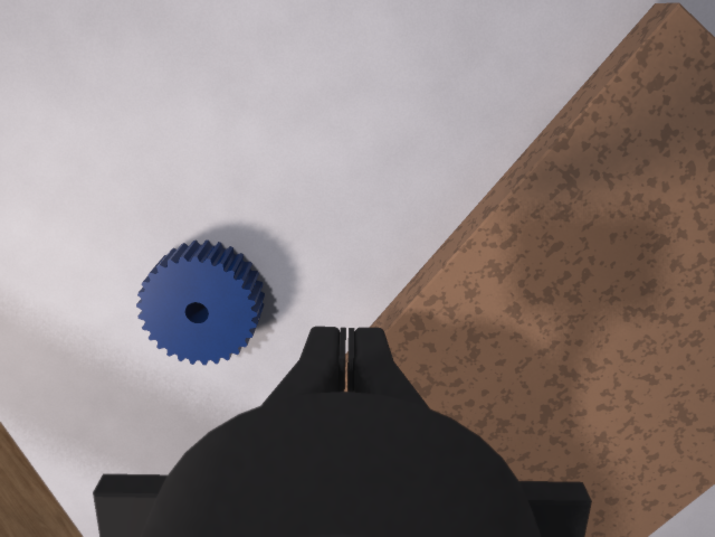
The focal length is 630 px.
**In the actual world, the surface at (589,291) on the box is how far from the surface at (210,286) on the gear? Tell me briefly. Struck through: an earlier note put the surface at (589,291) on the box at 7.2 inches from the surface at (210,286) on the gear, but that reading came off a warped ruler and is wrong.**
approx 5.9 inches

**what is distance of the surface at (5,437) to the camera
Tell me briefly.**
Somewhere near 55.1 inches.

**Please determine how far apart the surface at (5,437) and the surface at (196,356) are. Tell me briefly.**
Around 54.4 inches.

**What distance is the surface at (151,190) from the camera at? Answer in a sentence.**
The depth is 10.3 inches.

